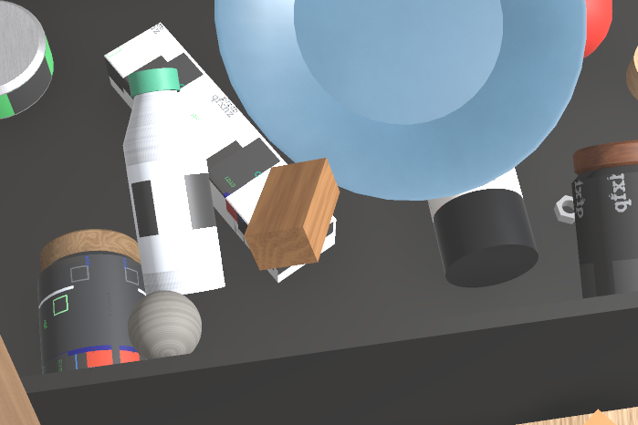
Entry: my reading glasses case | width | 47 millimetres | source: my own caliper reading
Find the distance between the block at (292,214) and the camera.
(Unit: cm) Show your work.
Physical span ≈ 4.1 cm
Opposite edges: (258, 203), (328, 225)
Span in the image = √((328 − 258)² + (225 − 203)²) = 73 px
Focal length ≈ 1110 px
Distance = focal length × physical span / span in the image = 1110 × 4.1 / 73 = 62.3 cm
